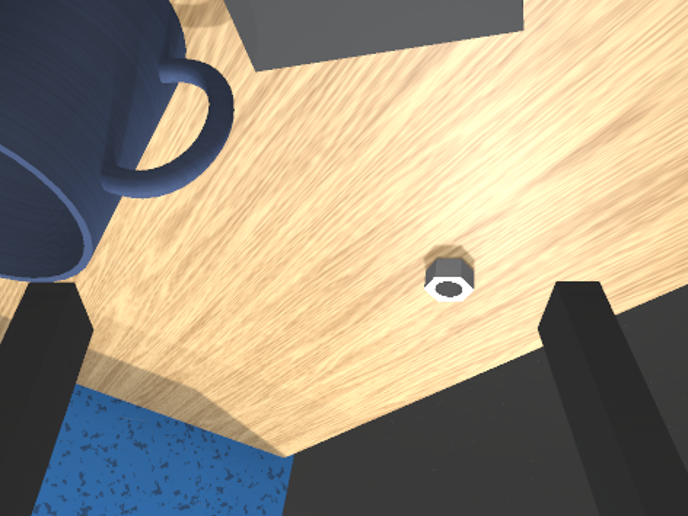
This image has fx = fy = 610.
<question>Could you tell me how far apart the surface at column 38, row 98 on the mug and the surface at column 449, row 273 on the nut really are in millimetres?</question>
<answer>Approx. 238 mm.</answer>
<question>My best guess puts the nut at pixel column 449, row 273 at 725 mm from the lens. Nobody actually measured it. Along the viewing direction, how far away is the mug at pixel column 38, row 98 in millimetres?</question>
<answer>Approx. 191 mm.</answer>
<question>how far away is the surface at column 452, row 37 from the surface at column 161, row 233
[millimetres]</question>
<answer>Approx. 251 mm.</answer>
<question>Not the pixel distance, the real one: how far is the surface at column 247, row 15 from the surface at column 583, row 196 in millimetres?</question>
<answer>Approx. 191 mm.</answer>
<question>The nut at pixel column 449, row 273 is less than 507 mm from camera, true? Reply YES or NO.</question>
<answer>YES.</answer>
